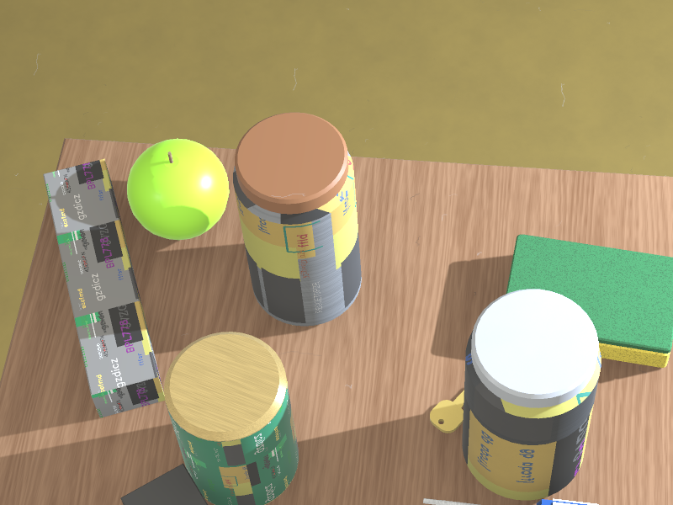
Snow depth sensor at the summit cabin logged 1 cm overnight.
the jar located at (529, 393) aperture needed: 8 cm
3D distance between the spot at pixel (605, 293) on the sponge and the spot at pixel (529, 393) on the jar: 19 cm
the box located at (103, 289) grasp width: 5 cm
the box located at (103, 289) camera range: 104 cm
